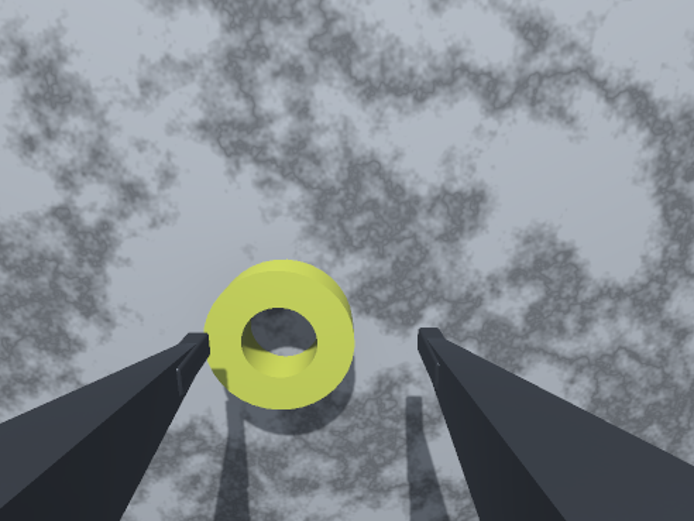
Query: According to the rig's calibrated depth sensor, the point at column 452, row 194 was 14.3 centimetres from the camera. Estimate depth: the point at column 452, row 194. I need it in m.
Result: 0.143
